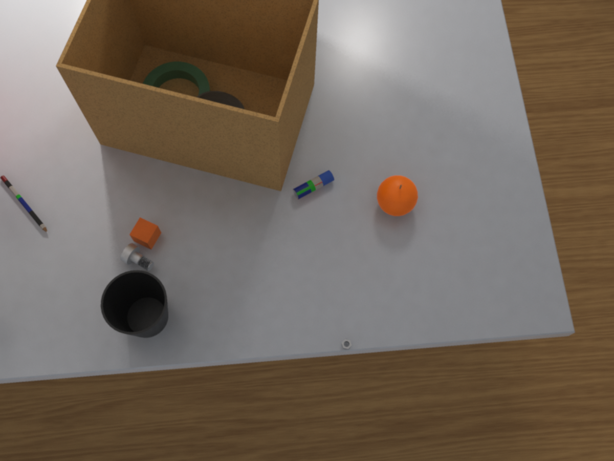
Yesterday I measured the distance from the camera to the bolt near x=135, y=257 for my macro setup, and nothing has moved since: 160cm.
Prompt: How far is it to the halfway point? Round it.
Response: 80cm

